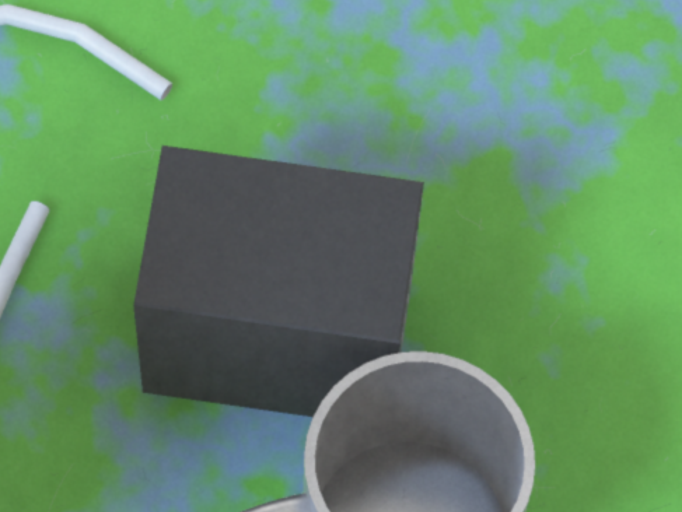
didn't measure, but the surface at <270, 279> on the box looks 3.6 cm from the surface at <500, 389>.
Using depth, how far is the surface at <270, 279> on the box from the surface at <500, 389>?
7.6 cm

